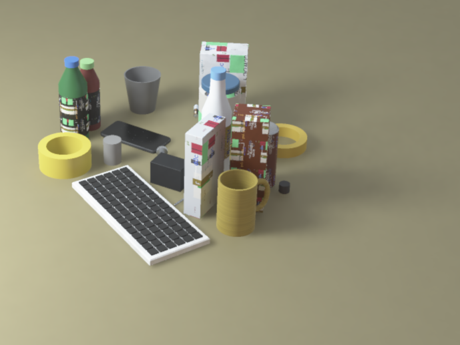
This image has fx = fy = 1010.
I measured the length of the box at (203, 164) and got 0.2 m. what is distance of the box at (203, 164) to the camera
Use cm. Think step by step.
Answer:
Real size ≈ 20.0 cm (given)
Edge pixels: (201, 216), (206, 116)
Size in pixels = √((206 − 201)² + (216 − 116)²) = 100 px
Distance from the camera = focal length × real size ÷ size in pixels = 1010 × 20.0 ÷ 100 = 202.0 cm
